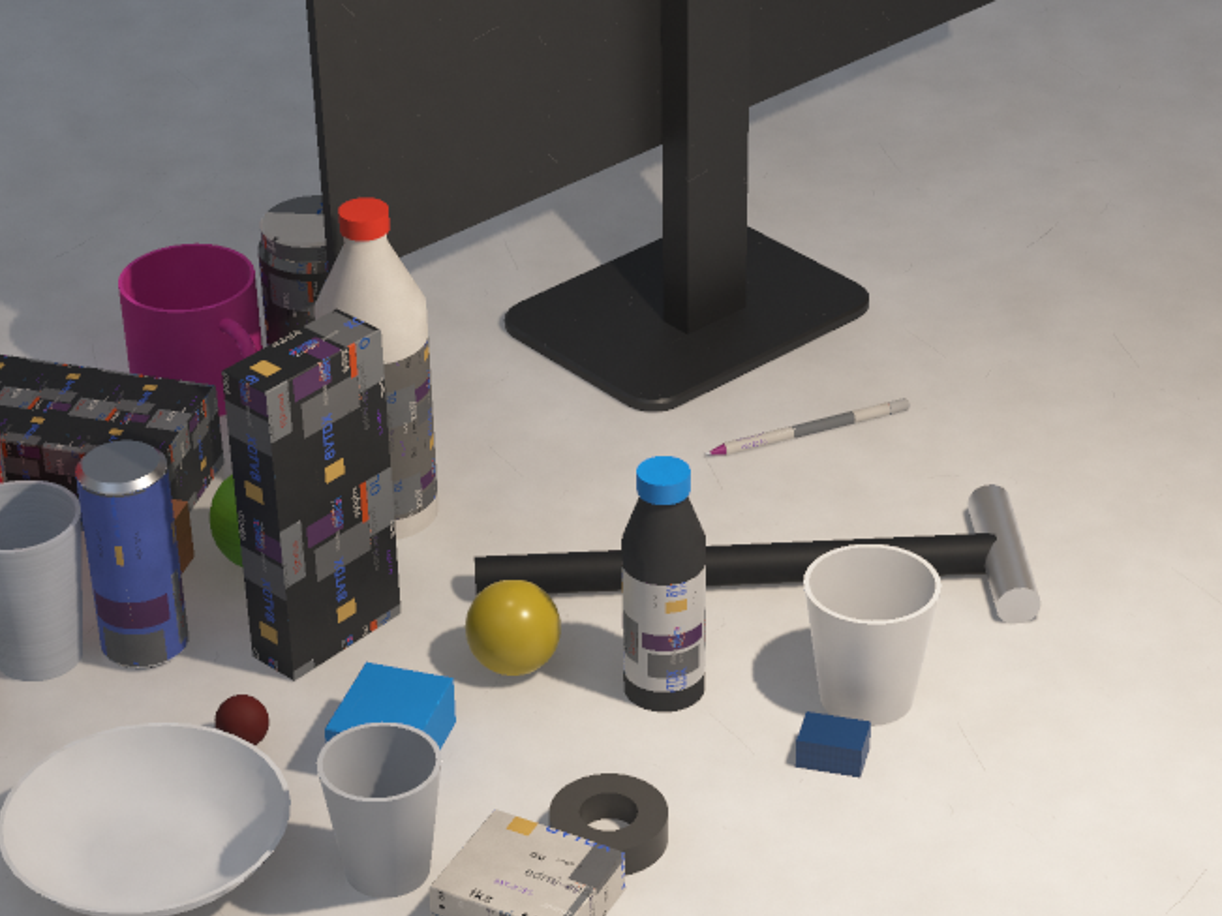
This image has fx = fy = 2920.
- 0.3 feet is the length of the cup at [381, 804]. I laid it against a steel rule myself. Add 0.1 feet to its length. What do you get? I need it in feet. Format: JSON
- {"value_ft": 0.4}
